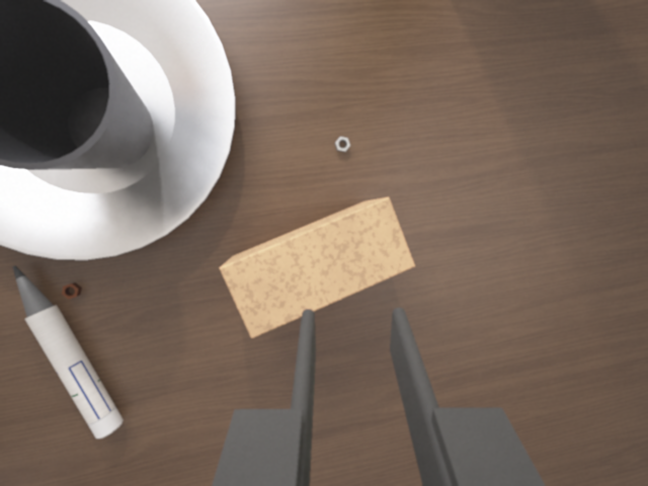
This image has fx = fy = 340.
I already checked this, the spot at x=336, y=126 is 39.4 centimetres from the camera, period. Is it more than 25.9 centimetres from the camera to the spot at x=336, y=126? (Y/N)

Y.

